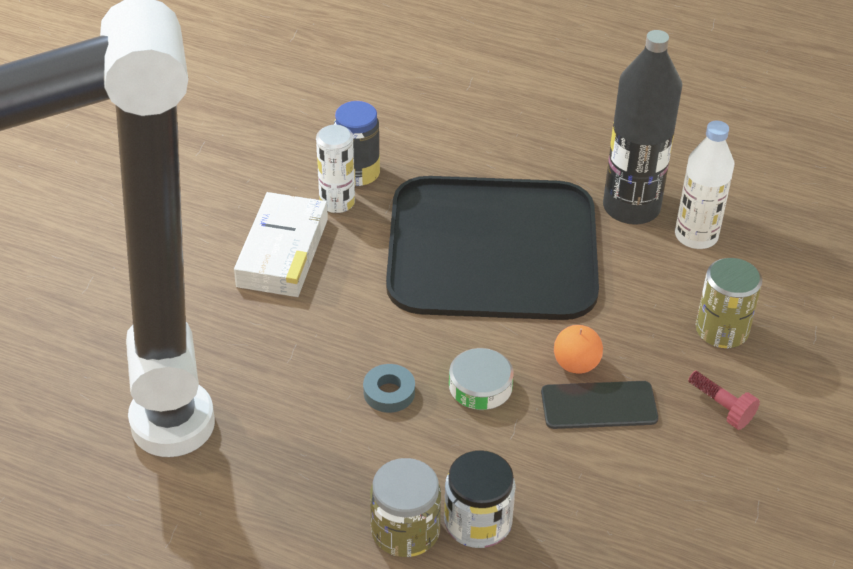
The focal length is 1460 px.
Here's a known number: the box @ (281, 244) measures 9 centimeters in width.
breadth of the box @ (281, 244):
9 centimeters
